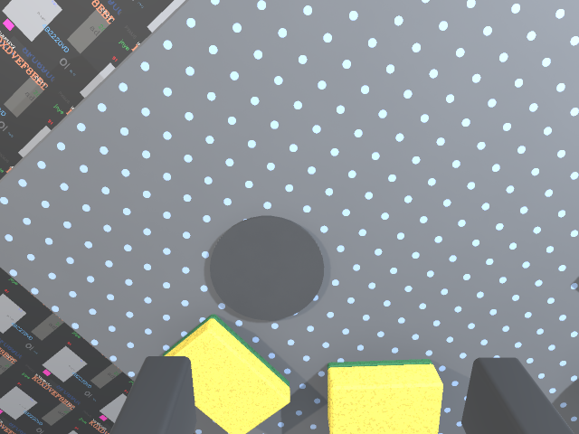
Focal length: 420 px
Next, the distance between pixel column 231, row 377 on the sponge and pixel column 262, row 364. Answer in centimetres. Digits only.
3
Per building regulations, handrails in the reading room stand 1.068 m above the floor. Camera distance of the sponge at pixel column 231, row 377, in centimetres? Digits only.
35
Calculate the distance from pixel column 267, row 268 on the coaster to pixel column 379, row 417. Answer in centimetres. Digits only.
16.1
